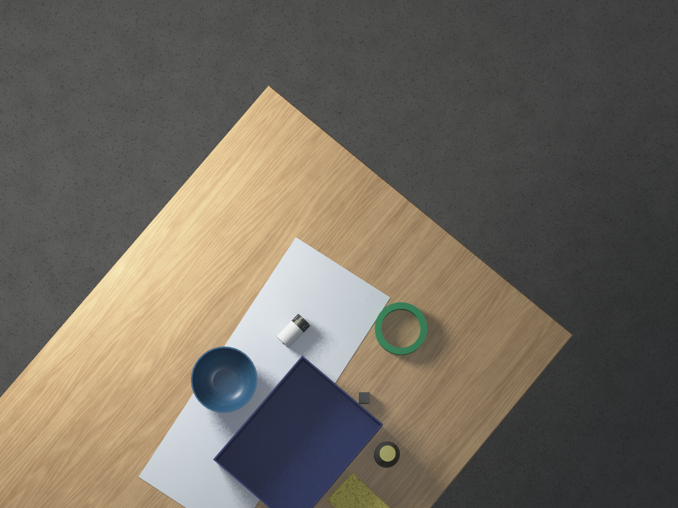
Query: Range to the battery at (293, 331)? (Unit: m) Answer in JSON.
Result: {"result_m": 3.81}
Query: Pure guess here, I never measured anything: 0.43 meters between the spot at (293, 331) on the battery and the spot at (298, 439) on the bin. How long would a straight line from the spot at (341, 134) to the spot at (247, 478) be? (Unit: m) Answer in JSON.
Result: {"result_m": 1.3}
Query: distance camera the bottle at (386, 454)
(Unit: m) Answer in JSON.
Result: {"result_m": 3.72}
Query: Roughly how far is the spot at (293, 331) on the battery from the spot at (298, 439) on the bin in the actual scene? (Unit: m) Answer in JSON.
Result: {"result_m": 0.21}
